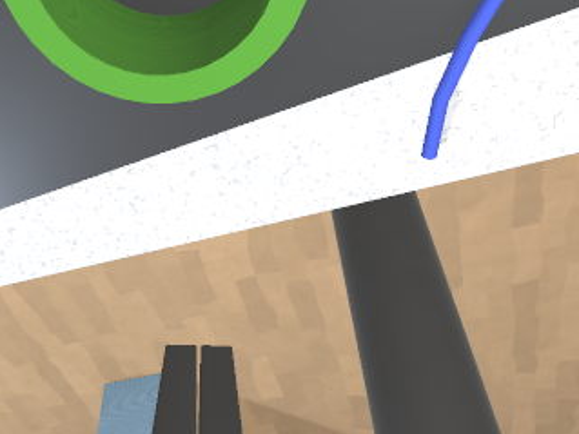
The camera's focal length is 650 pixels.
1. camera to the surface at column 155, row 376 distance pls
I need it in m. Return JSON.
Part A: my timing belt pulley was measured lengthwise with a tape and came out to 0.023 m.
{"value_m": 1.728}
